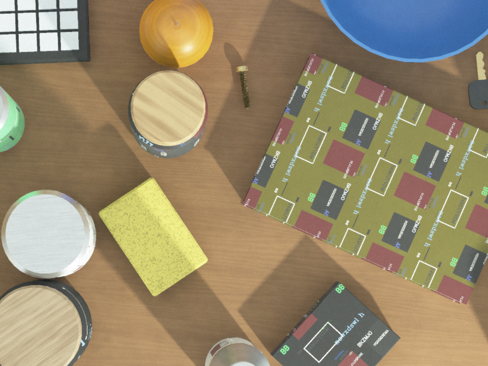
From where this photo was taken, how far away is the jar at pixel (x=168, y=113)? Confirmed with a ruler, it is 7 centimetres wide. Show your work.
Real size = 7.0 cm (from the question)
Endpoints: (128, 114), (207, 114)
Size in the image = 207 - 128 = 79 px
Focal length ~ 1340 px
Depth = focal length * real size / size in the image = 1340 * 7.0 / 79 = 118.7 cm
